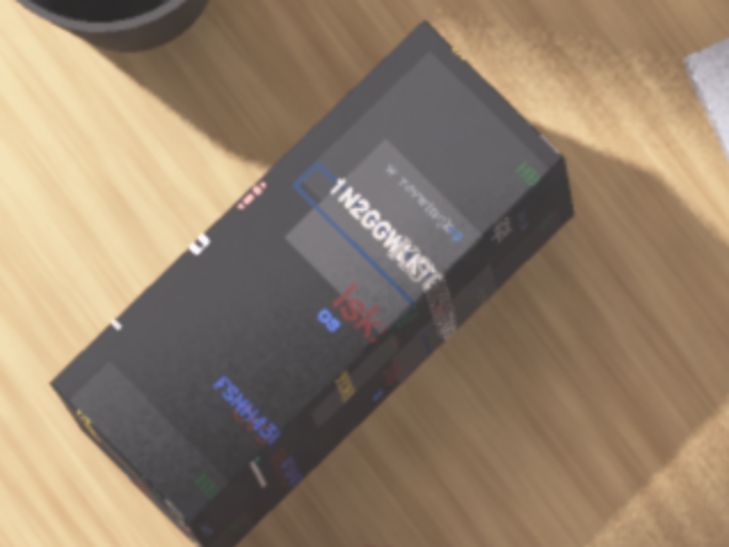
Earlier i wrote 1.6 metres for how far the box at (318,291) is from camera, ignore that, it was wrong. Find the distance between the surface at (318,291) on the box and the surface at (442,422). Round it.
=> 0.1 metres.
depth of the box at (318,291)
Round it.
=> 2 metres.
